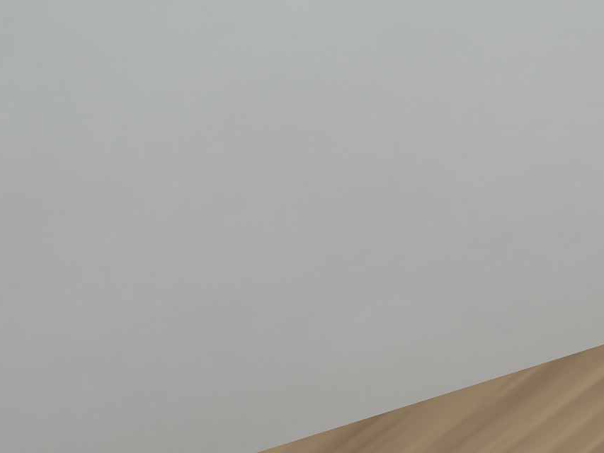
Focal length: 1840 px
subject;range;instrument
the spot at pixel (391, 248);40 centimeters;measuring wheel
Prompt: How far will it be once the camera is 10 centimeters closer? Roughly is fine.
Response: 30 centimeters

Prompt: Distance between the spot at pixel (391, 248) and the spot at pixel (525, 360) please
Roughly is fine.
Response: ~10 centimeters

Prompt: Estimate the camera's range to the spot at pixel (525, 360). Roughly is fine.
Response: ~48 centimeters

